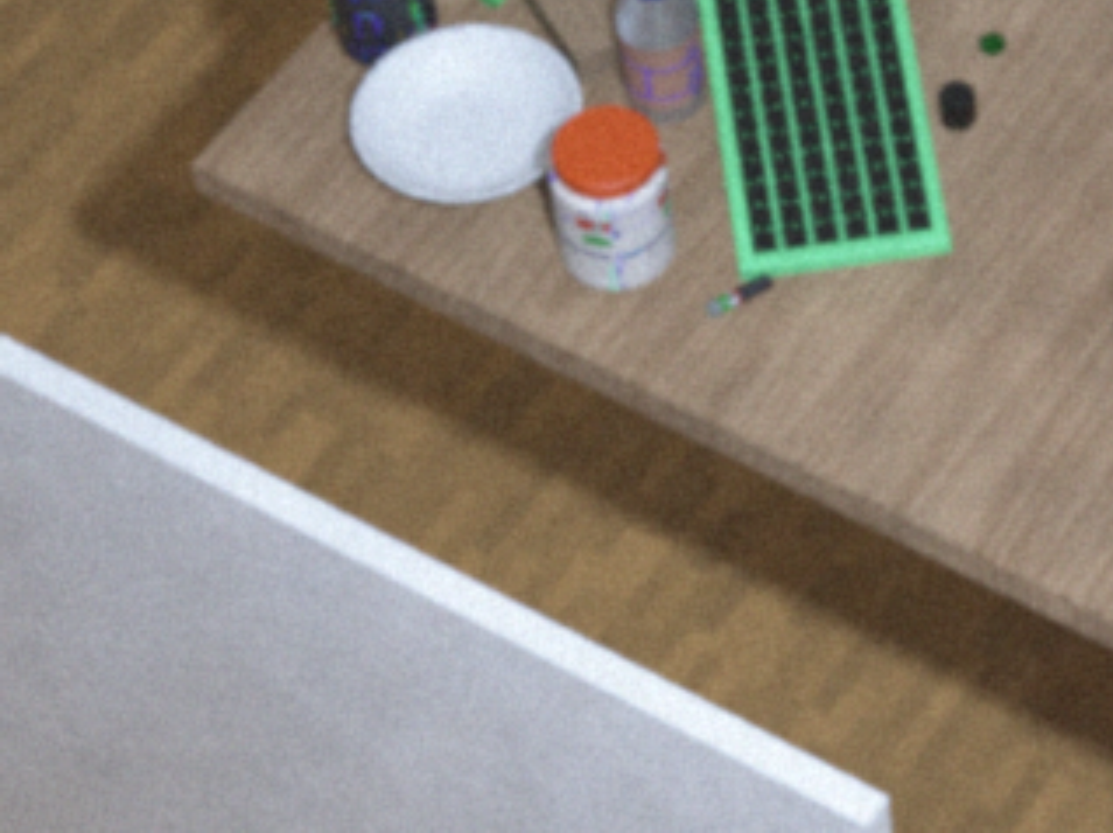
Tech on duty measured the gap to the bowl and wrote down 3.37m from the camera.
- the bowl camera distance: 3.37m
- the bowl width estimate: 0.15m
